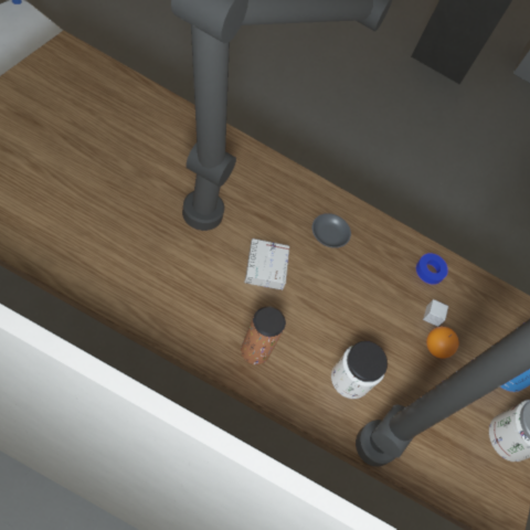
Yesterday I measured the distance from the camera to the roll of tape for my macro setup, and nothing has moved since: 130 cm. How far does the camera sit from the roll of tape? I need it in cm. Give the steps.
Distance = 130.0 cm (your figure)
There's nothing to calculate: the depth is 130.0 cm.
